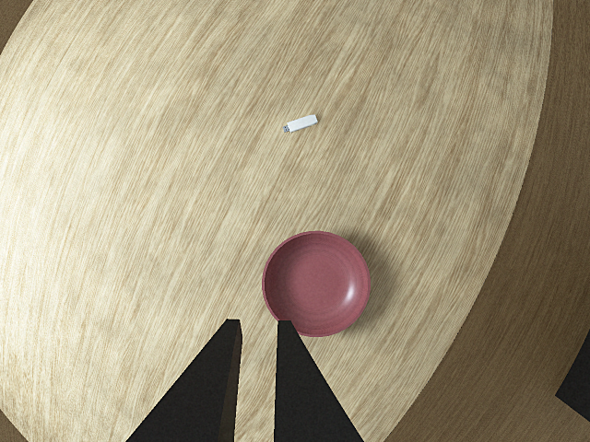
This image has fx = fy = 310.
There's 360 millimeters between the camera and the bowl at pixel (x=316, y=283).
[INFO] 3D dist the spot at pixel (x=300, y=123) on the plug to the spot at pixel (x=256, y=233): 147 millimeters
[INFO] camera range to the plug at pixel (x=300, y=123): 366 millimeters
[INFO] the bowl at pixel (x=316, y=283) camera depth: 360 millimeters
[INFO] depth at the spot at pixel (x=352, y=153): 364 millimeters
